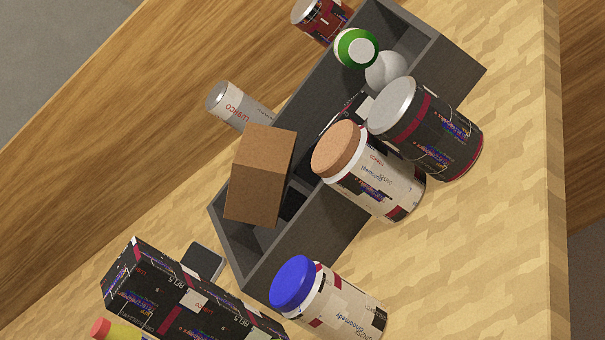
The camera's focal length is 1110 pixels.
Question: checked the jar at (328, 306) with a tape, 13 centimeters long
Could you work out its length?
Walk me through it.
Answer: Real span ≈ 13.0 cm (your figure)
There's nothing to calculate: the length is 13.0 cm.
